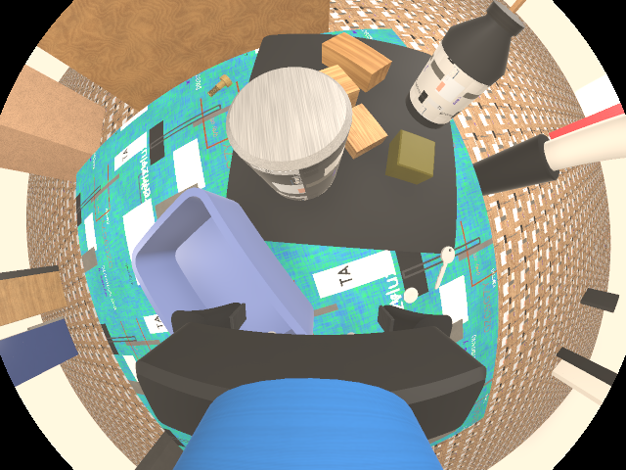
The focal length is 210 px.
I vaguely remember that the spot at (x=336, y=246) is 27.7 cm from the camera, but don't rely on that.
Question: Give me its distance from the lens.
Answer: 20.9 cm

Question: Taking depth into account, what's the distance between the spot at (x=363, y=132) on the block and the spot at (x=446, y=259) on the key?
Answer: 16.6 cm

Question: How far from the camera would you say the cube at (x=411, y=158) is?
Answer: 16.8 cm

